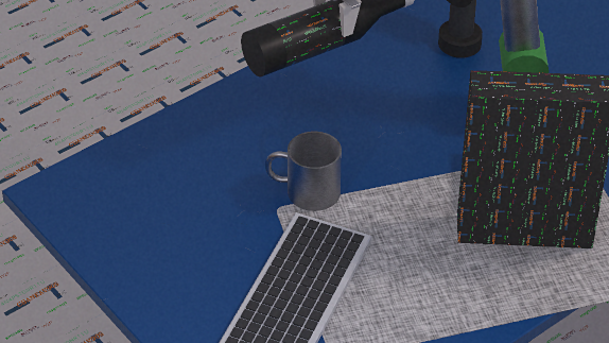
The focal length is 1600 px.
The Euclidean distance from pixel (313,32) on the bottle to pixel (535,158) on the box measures 0.41 m.
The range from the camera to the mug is 2.52 m.
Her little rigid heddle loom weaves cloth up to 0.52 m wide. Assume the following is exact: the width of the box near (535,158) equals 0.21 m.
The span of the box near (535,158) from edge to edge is 0.21 m.
